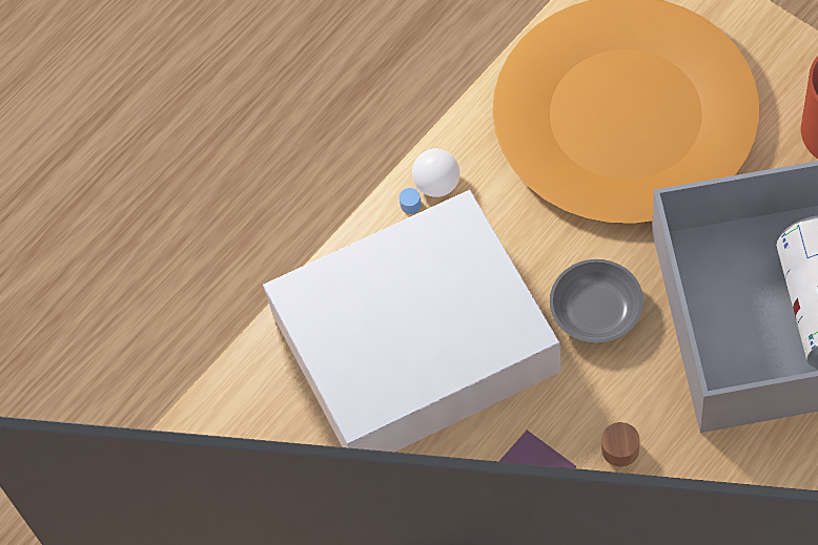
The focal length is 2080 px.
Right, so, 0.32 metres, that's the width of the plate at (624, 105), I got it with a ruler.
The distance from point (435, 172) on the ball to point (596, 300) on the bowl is 0.24 metres.
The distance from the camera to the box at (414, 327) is 2.33 metres.
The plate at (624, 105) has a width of 0.32 metres.
